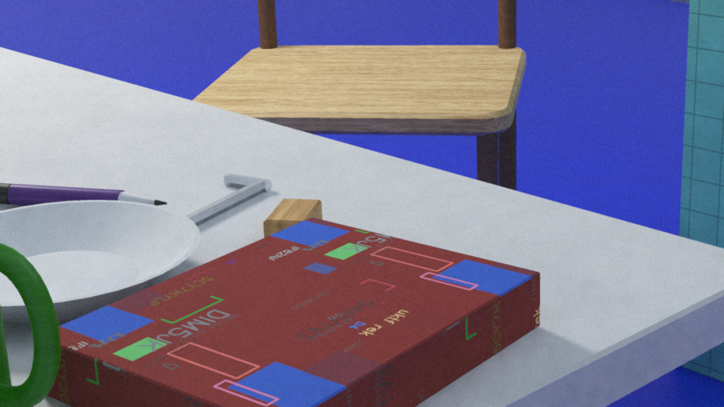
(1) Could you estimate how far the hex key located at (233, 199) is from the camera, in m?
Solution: 0.79
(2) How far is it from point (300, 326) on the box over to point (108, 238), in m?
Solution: 0.21
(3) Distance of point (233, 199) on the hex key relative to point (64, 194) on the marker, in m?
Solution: 0.1
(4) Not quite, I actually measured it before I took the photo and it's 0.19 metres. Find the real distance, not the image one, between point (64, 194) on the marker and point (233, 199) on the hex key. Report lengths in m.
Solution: 0.19
